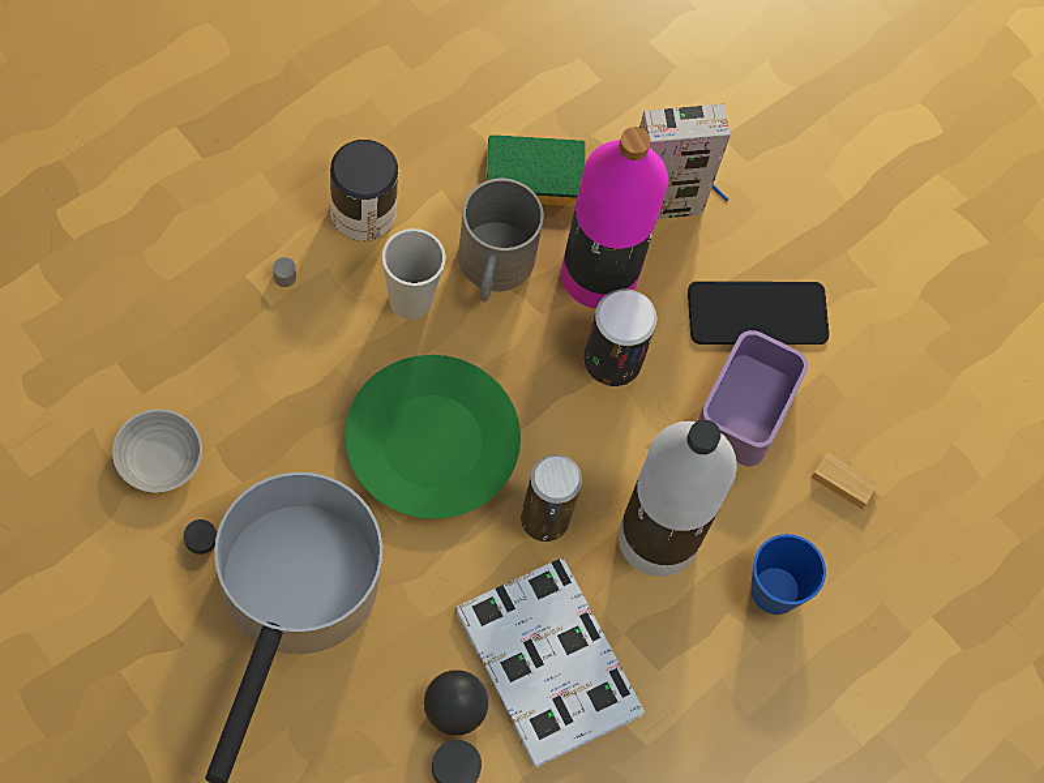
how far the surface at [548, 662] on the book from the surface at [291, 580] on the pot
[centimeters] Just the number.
28
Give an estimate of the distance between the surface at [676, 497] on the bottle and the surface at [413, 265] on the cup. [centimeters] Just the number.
46
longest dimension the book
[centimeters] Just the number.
19
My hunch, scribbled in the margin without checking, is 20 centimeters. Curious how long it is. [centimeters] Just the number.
19
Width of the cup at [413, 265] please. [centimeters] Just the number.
6
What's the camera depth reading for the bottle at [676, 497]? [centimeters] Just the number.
202
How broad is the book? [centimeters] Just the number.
13
